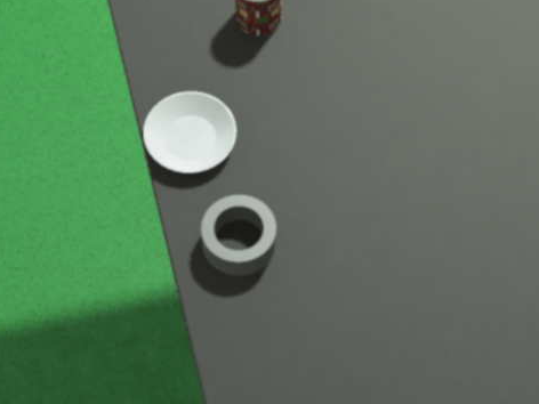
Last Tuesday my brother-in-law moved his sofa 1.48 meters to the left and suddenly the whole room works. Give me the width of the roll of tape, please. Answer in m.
0.11

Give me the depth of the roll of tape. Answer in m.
3.39

